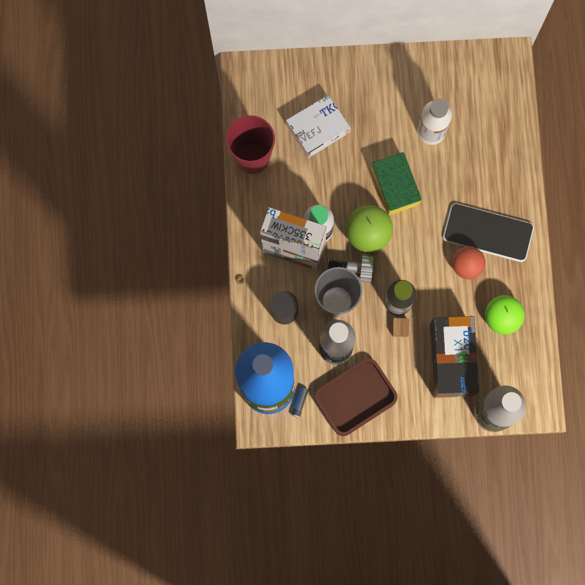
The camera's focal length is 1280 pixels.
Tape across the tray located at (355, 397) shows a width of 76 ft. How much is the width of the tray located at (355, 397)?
Roughly 0.4 ft. The 76 ft figure must have the wrong number or unit.
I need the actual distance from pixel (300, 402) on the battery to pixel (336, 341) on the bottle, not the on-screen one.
It comes to 0.6 ft.
